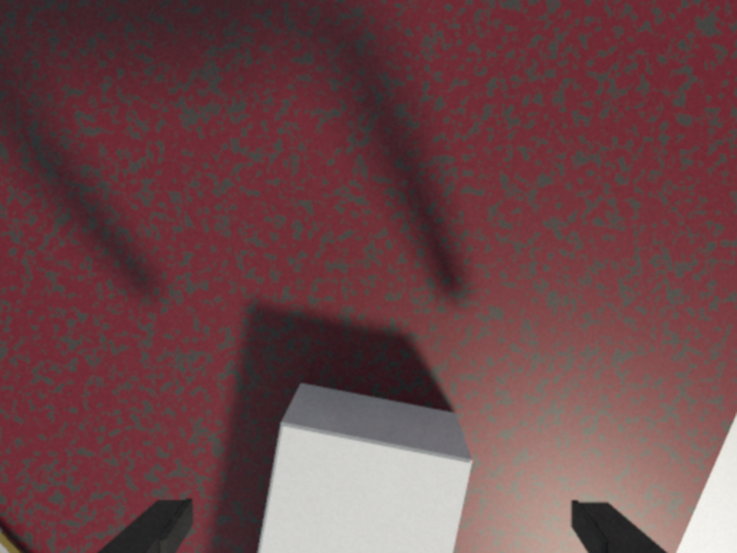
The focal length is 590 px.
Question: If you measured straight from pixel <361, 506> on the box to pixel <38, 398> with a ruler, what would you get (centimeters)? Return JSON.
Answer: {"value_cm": 12.2}

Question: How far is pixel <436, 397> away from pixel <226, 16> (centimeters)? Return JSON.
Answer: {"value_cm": 14.4}

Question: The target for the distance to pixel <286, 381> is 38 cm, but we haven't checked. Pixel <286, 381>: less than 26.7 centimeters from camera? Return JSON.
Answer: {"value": true}

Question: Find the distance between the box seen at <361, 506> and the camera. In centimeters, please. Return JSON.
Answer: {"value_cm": 16.5}

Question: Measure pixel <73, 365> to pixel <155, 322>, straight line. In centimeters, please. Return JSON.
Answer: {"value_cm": 3.3}

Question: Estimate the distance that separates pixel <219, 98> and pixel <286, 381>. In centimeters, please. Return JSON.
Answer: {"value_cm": 9.7}

